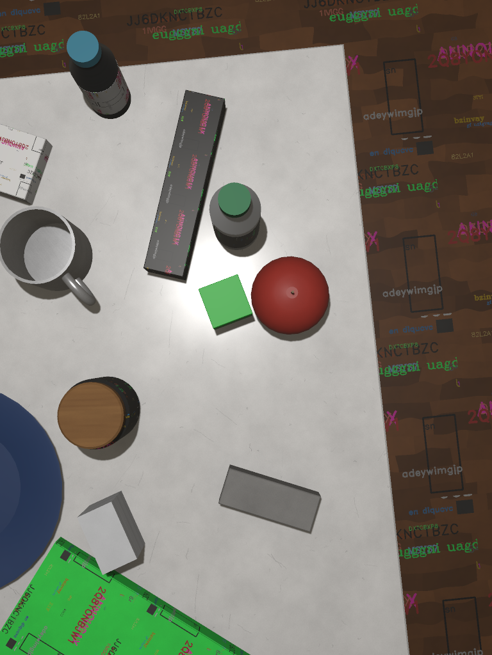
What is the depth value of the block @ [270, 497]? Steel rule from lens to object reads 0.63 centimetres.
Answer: About 76.1 centimetres, going by the photo. Is 0.63 centimetres a typo?
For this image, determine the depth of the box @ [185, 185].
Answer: 76.4 centimetres.
